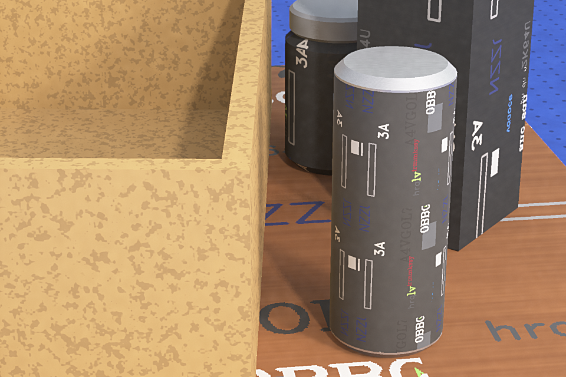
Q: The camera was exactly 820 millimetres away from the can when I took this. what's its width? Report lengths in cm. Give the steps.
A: Depth ≈ 82.0 cm (given)
Edge pixels: (331, 200), (449, 203)
Size in the image = √((449 - 331)² + (203 - 200)²) = 118 px
Focal length ≈ 1340 px
Actual size = depth × size in the image / focal length = 82.0 × 118 / 1340 = 7.2 cm
